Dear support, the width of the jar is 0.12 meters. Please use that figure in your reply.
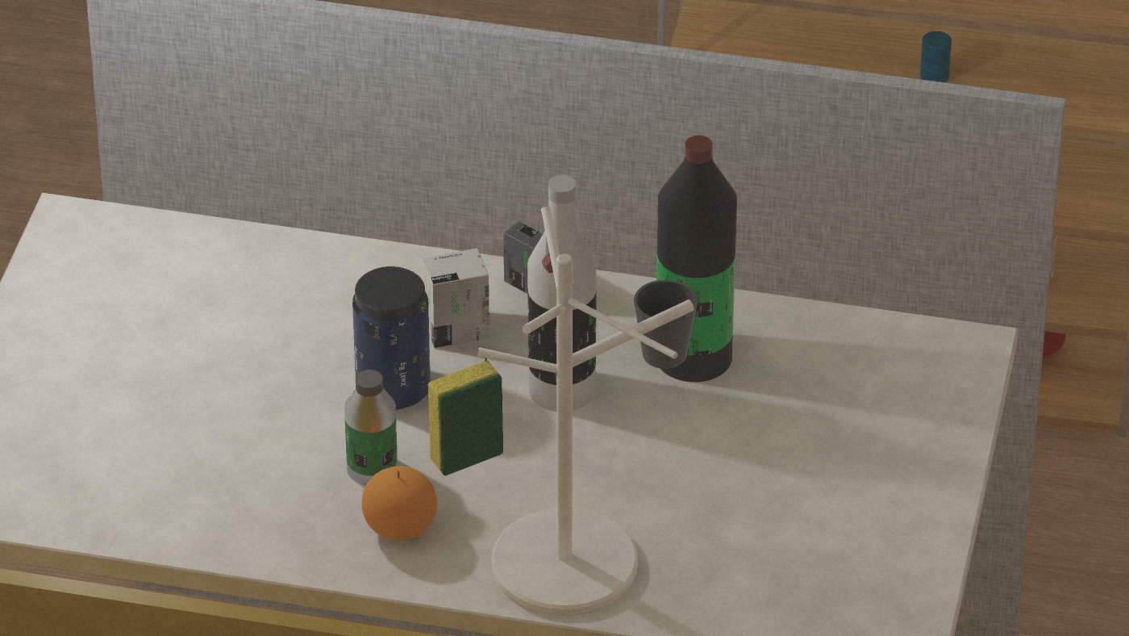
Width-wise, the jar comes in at 0.12 meters.
